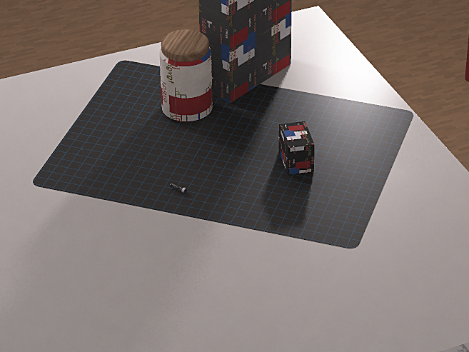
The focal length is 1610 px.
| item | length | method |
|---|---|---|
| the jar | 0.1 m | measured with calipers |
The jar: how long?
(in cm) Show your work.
Actual size = 10.0 cm, as given
No estimate is needed, so the answer is 10.0 cm.
